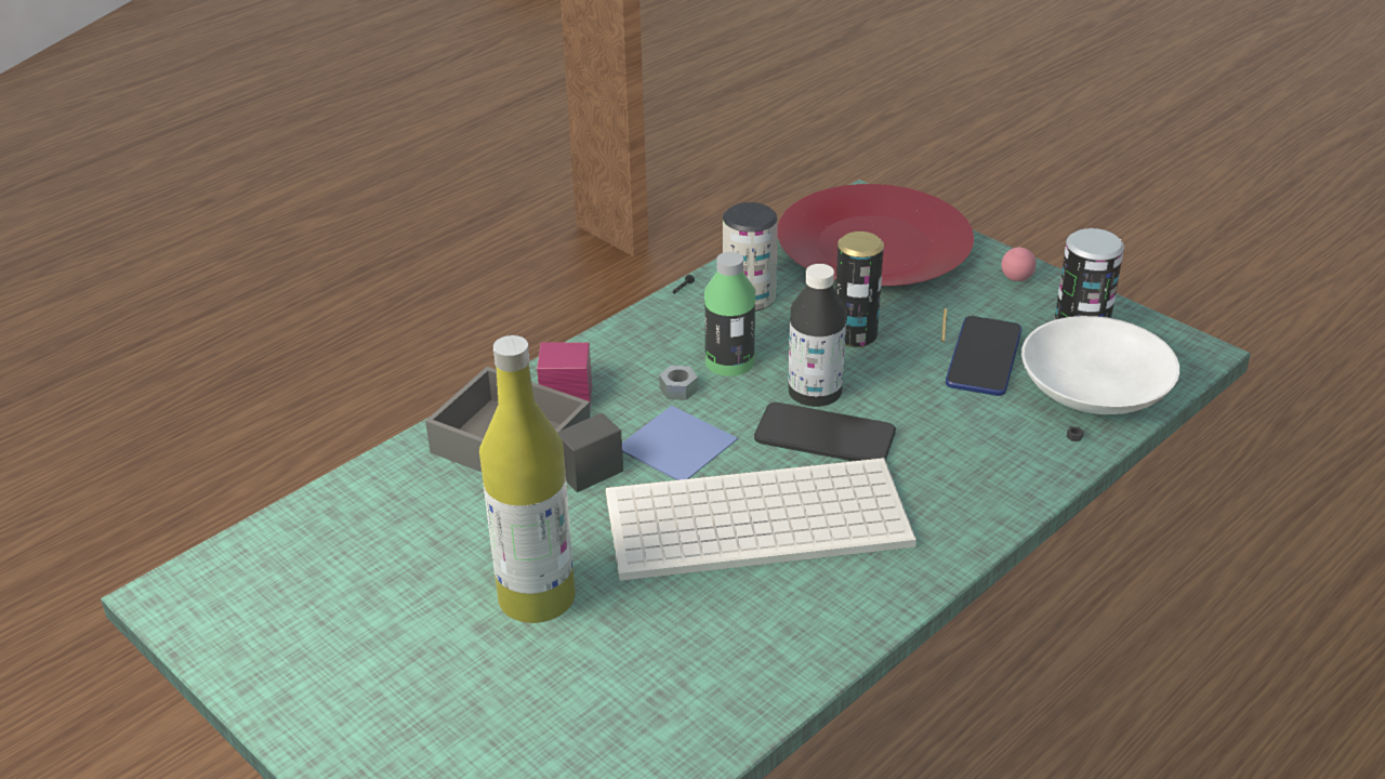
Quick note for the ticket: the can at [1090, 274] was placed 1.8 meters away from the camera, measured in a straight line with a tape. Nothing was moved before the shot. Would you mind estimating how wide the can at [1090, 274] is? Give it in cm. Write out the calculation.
Depth ≈ 180.0 cm (as stated)
Edges: (1061, 272), (1118, 280)
Size in the image = √((1118 - 1061)² + (280 - 272)²) = 58 px
Focal length ≈ 1540 px
True size = depth × size in the image / focal length = 180.0 × 58 / 1540 = 6.8 cm
